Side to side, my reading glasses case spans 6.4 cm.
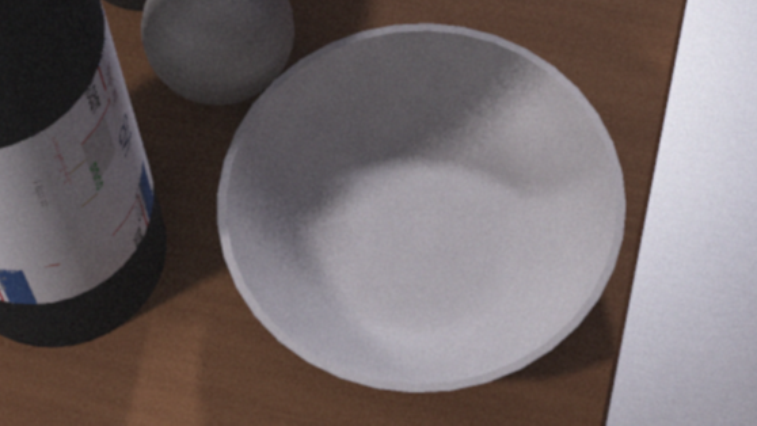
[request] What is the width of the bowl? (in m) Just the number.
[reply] 0.141
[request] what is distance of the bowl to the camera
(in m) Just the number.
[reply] 0.726
